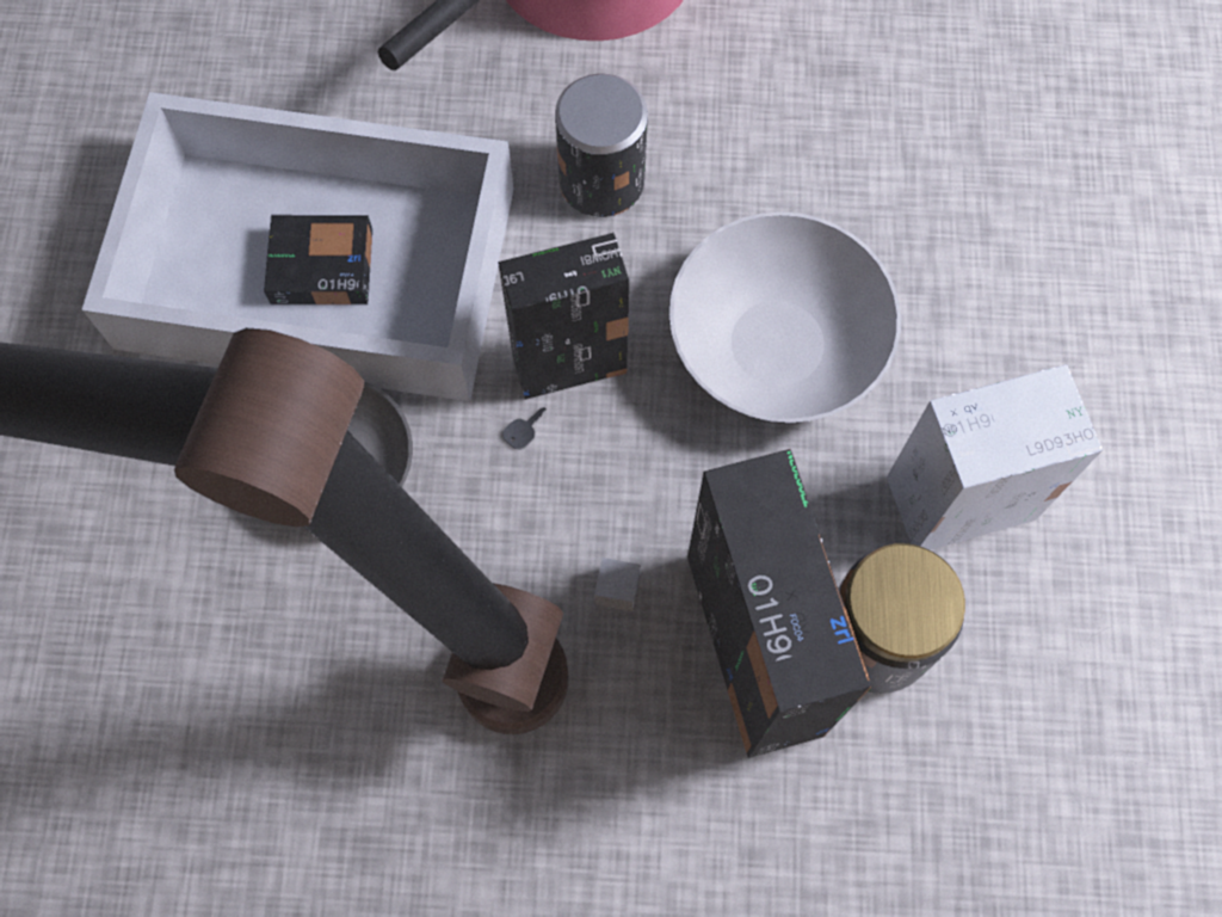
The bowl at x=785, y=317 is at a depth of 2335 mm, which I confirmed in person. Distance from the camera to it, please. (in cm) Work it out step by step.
Depth ≈ 233.5 cm, as given
There's nothing to calculate: the depth is 233.5 cm.
